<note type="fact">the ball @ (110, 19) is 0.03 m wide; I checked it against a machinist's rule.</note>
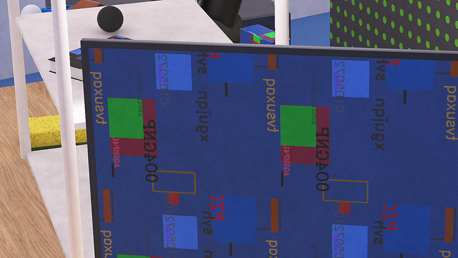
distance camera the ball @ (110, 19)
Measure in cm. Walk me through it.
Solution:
Physical size = 3.0 cm (from the question)
Opposite edges: (100, 28), (119, 10)
Size in pixels = √((119 − 100)² + (28 − 10)²) = 26 px
Focal length ≈ 1460 px
Distance from the camera = focal length × physical size ÷ size in pixels = 1460 × 3.0 ÷ 26 = 168.5 cm
